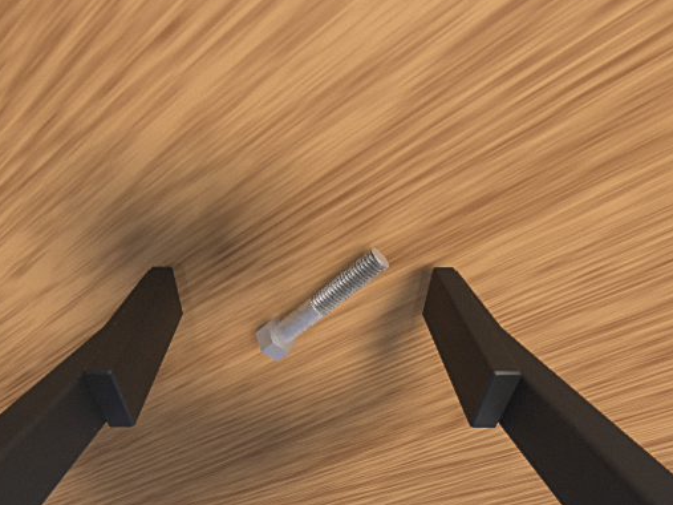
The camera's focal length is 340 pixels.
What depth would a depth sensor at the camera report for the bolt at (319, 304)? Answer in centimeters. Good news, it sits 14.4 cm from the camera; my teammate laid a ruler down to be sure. 14.4
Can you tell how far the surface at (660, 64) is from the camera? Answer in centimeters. 11.2
